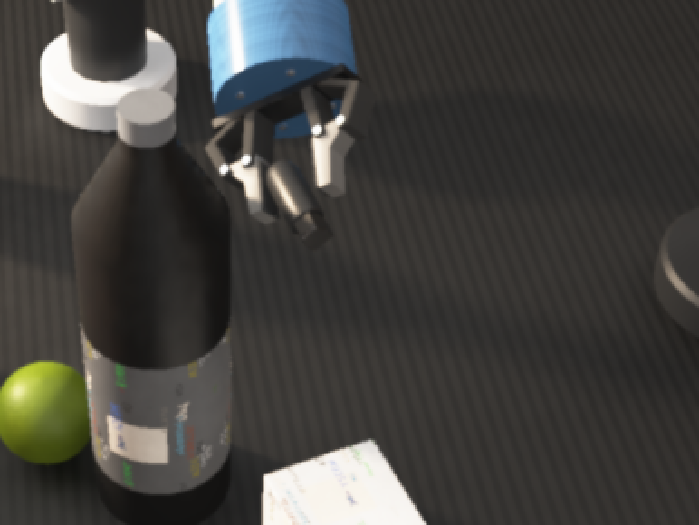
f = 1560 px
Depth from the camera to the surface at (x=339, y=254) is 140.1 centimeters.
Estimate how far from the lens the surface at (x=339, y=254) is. 140.1 centimeters
